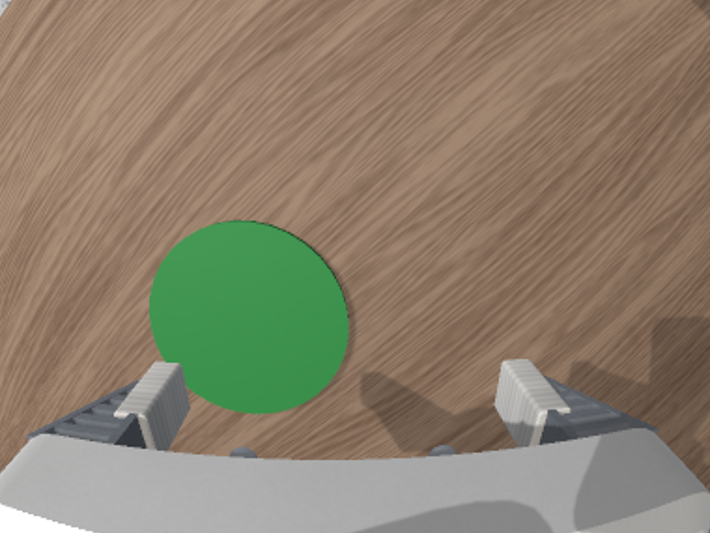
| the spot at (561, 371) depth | 19.6 cm. |
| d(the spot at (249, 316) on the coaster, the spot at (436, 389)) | 9.7 cm. |
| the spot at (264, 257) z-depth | 17.6 cm. |
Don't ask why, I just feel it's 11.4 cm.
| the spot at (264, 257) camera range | 17.6 cm. |
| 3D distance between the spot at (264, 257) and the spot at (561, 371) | 16.1 cm. |
